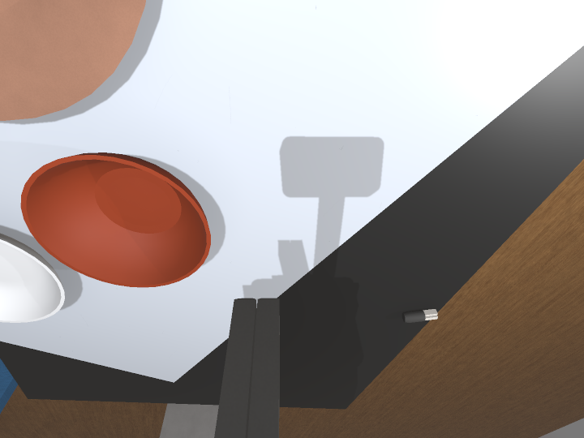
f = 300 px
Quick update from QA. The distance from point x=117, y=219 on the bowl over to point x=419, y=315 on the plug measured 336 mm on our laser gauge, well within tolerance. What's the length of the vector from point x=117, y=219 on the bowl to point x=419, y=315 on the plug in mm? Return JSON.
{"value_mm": 336}
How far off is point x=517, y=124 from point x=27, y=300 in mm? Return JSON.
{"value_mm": 456}
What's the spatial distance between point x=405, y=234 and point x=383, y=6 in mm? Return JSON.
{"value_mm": 185}
